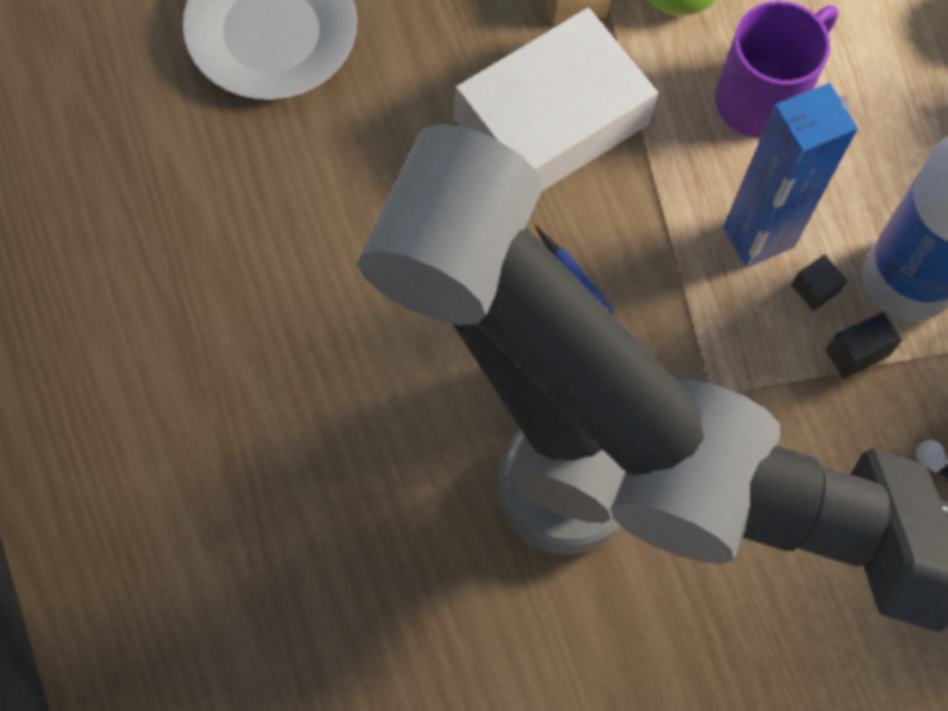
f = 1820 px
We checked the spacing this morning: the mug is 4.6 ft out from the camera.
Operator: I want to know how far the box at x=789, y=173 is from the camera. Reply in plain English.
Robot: The range from the camera to the box at x=789, y=173 is 4 ft.
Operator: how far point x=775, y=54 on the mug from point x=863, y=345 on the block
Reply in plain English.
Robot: From point x=775, y=54 on the mug to point x=863, y=345 on the block it is 0.8 ft.
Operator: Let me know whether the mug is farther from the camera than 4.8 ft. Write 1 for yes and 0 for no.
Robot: 0
